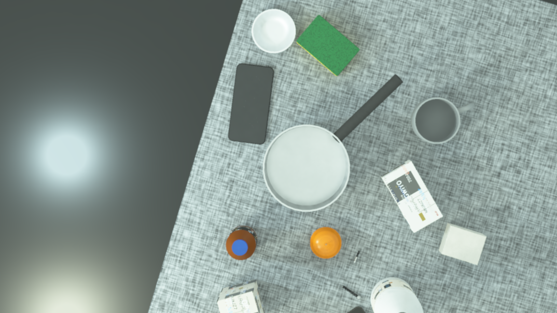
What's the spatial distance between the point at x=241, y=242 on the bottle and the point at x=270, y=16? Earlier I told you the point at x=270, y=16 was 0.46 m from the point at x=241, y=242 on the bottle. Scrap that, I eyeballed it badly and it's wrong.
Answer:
roughly 0.47 m
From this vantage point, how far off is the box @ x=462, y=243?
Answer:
roughly 2.93 m
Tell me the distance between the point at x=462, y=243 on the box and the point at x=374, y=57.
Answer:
roughly 0.41 m
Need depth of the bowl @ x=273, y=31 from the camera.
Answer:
roughly 2.98 m
